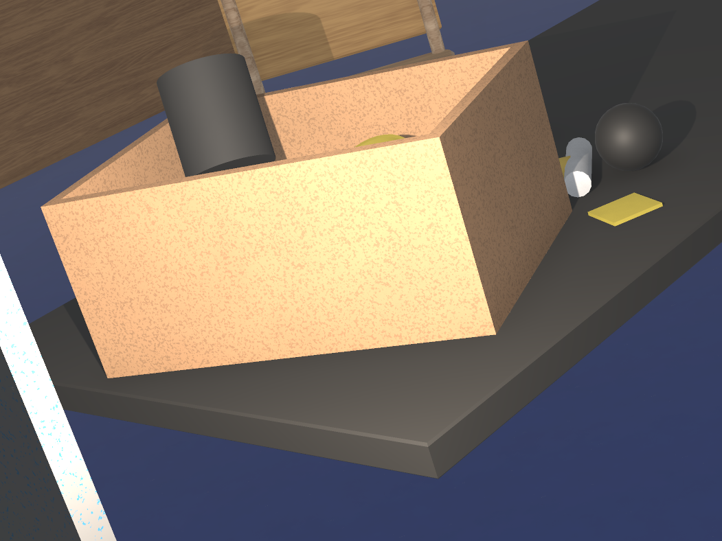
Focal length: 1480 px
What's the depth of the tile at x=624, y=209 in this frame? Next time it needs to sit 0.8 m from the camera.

1.4 m

